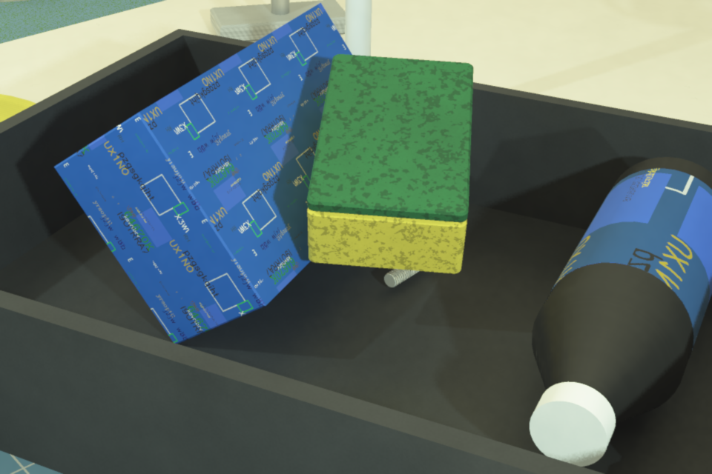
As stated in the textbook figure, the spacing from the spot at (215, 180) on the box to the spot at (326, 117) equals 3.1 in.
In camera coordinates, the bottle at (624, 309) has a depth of 21.7 in.
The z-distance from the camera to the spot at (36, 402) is 21.2 in.
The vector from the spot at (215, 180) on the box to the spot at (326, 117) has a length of 3.1 in.
